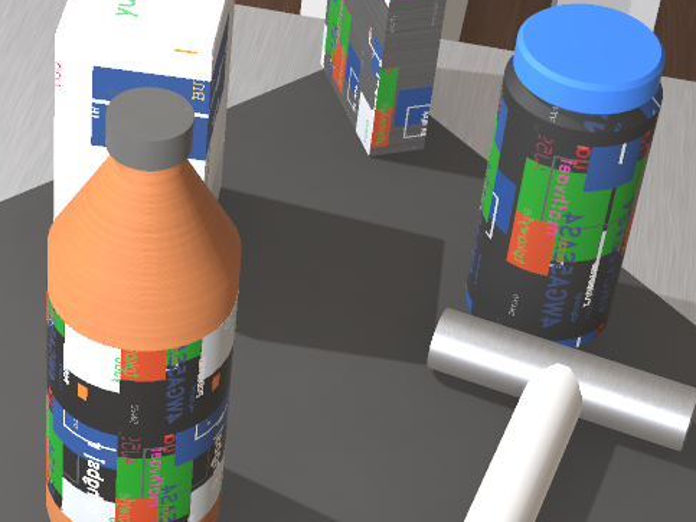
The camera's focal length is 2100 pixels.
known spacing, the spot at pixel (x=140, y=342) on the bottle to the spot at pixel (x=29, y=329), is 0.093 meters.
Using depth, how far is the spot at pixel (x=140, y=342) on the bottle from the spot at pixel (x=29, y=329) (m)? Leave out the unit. 0.093
